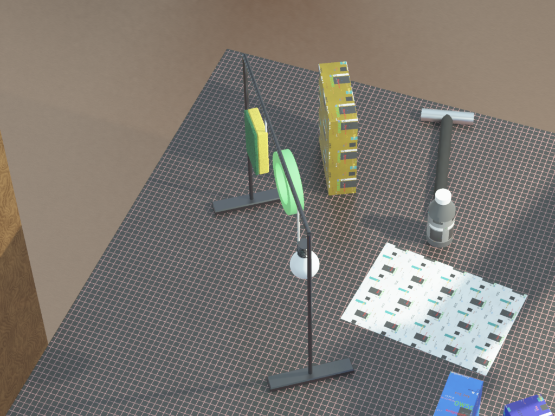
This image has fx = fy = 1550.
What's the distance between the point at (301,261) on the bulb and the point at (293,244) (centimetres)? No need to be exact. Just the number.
39
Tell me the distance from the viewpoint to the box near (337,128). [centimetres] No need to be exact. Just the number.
300
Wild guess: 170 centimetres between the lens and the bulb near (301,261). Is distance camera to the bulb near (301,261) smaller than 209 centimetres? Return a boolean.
False
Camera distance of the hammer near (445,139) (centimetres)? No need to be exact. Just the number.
321
